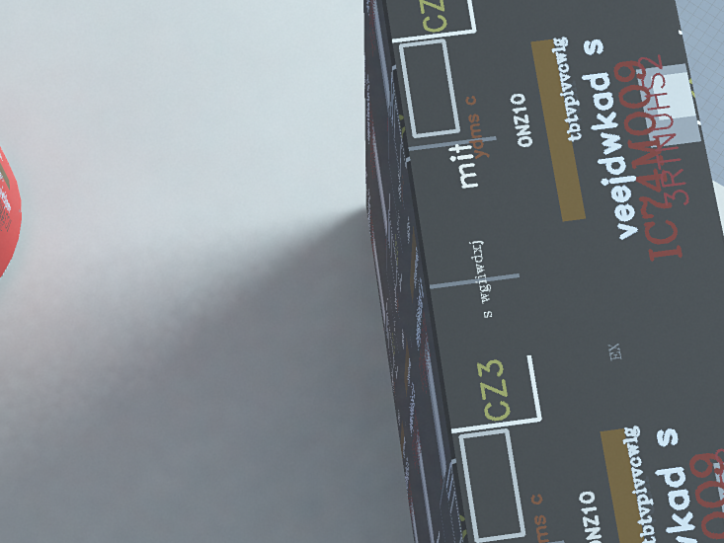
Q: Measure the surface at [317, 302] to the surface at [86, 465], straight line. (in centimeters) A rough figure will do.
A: 9
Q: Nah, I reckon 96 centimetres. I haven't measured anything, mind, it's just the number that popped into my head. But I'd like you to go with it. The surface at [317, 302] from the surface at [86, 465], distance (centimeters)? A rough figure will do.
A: 9
